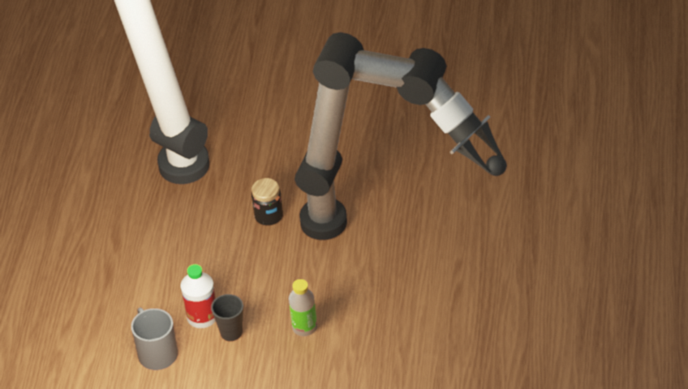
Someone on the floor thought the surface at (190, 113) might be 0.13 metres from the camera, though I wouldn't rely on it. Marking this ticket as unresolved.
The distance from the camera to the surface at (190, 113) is 4.49 metres.
